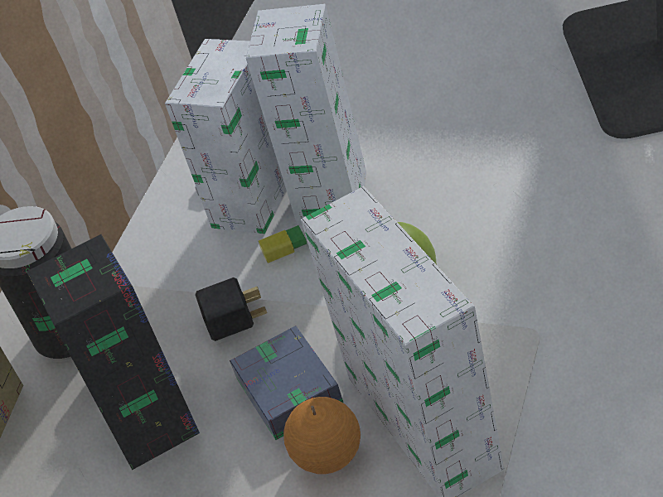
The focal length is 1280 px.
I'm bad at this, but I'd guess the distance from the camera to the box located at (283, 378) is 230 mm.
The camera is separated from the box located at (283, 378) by 1132 mm.
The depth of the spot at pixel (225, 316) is 1196 mm.
